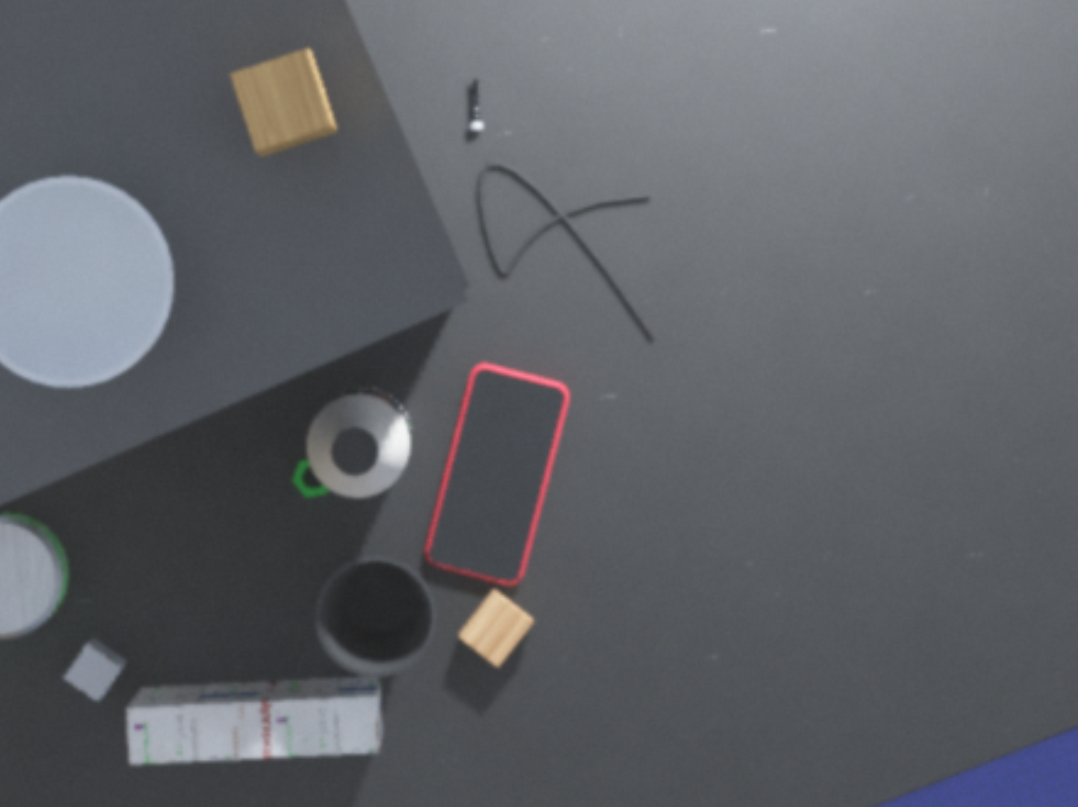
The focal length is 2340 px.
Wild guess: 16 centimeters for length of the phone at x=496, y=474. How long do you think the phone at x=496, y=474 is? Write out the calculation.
Depth ≈ 165.3 cm
Endpoints: (470, 575), (522, 376)
Apparent span = sqrt((522 - 470)^2 + (575 - 376)^2) = 206 px
Actual span = depth * apparent span / focal length = 165.3 * 206 / 2340 = 14.6 cm
